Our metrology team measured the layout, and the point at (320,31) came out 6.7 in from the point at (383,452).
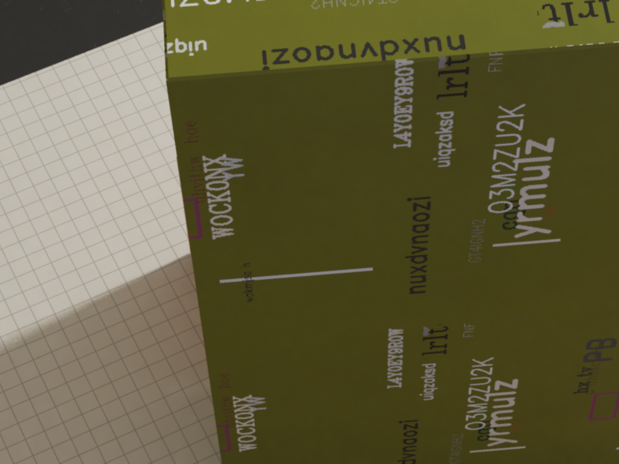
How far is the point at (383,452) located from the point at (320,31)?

6.7 in

